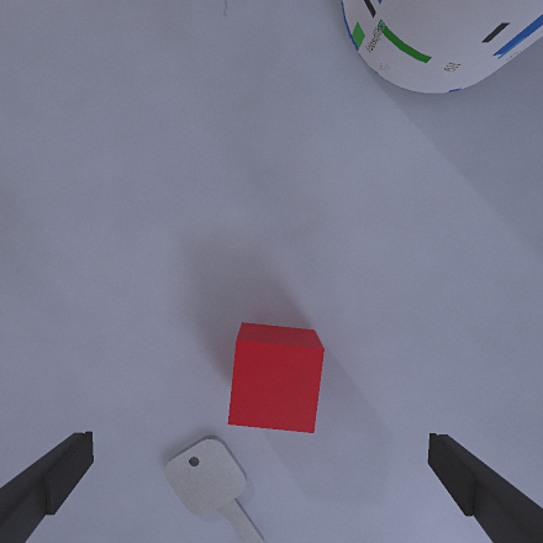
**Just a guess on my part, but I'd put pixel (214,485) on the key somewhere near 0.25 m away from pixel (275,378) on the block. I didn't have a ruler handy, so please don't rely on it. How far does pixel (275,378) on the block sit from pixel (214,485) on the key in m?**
approximately 0.06 m

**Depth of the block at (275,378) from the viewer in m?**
approximately 0.13 m

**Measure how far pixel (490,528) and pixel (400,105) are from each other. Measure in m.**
approximately 0.13 m

